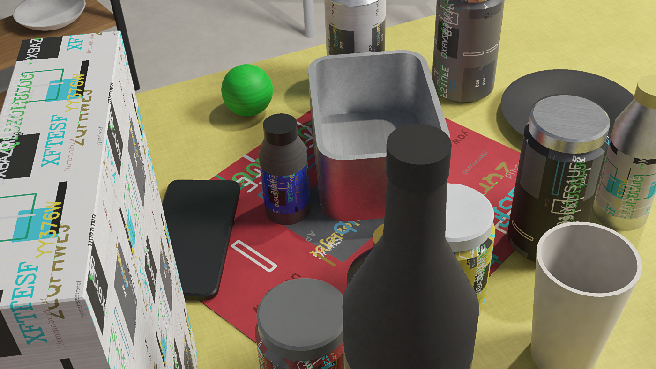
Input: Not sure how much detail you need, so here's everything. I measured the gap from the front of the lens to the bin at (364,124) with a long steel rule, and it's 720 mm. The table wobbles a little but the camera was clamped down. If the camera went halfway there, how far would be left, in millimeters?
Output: 360
